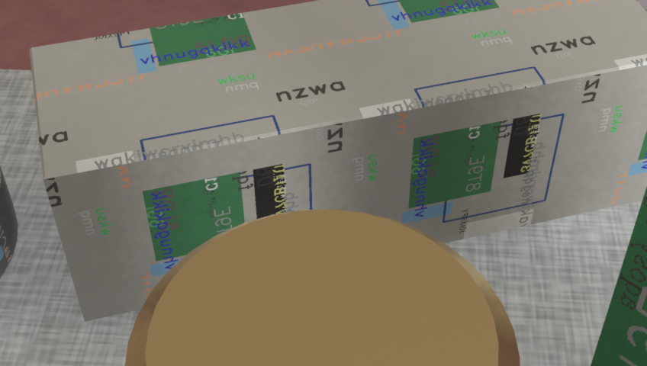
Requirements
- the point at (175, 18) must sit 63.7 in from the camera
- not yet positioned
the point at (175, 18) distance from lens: 75.2 in
